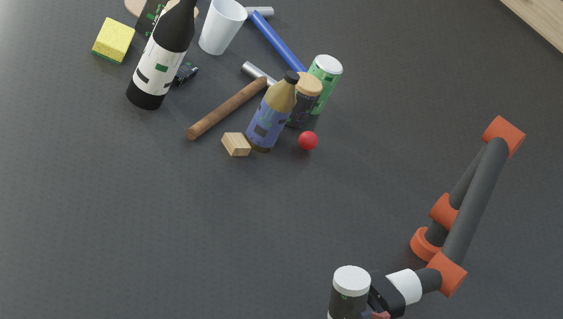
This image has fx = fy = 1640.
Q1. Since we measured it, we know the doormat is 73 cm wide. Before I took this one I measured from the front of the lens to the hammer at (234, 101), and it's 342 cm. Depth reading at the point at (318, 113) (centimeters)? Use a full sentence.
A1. The z-distance from the camera to the point at (318, 113) is 356 cm.

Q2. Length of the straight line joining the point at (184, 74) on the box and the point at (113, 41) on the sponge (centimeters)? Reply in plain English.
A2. Straight-line distance, the point at (184, 74) on the box to the point at (113, 41) on the sponge: 16 cm.

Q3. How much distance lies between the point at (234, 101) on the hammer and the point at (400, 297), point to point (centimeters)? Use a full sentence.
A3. The point at (234, 101) on the hammer and the point at (400, 297) are 68 cm apart.

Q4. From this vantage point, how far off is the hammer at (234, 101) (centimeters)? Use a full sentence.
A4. Relative to the camera, the hammer at (234, 101) sits at a depth of 342 cm.

